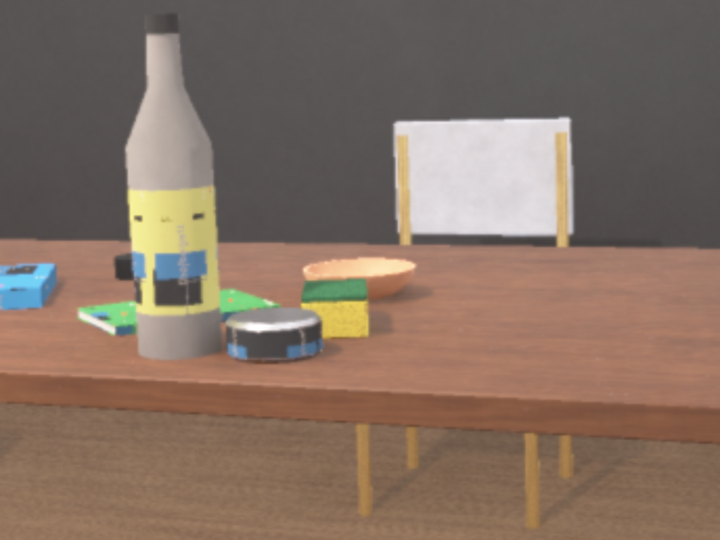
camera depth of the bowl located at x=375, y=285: 1.58 m
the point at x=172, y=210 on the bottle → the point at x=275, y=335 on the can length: 0.14 m
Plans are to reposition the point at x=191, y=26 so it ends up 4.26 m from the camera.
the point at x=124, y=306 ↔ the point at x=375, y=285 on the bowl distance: 0.26 m
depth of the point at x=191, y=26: 4.56 m
